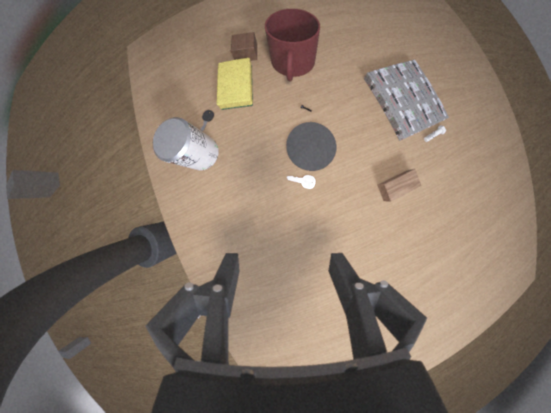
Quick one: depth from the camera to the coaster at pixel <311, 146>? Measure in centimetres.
36.5 cm
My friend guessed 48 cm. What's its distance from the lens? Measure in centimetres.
36.5 cm
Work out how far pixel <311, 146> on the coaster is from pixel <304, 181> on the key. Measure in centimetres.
6.2 cm
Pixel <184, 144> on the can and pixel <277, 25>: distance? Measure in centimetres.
27.3 cm
